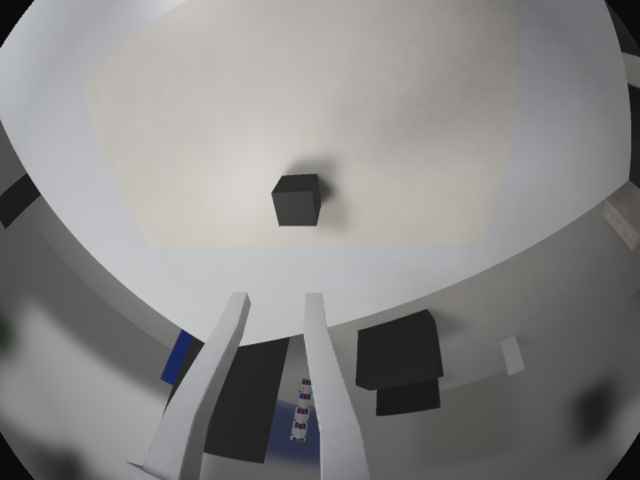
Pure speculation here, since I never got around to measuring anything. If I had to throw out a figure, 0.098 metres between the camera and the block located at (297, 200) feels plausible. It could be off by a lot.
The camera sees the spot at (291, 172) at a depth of 0.187 metres.
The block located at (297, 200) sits 0.168 metres from the camera.
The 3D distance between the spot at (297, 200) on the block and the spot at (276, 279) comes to 0.144 metres.
